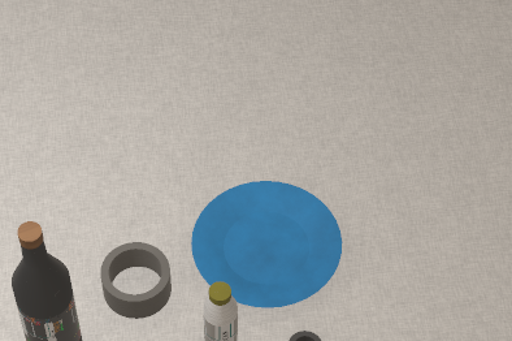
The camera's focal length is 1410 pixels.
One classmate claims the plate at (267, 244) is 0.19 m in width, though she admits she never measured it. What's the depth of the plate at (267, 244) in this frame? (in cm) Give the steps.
Actual span ~ 21.8 cm
Endpoints: (191, 244), (341, 244)
Span in the image = 341 - 191 = 150 px
Depth = focal length * actual span / span in the image = 1410 * 21.8 / 150 = 204.9 cm
